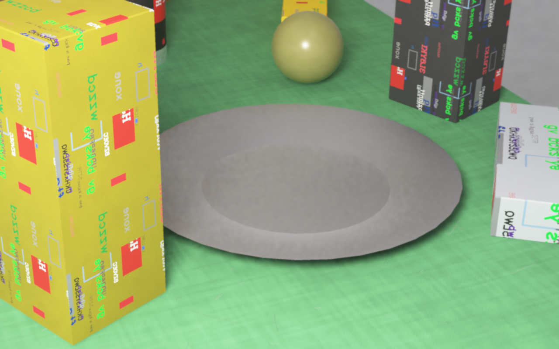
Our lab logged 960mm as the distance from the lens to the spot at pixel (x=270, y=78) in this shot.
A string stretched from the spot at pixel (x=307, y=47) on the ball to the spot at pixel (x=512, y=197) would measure 283mm.
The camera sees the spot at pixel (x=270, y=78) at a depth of 960mm.
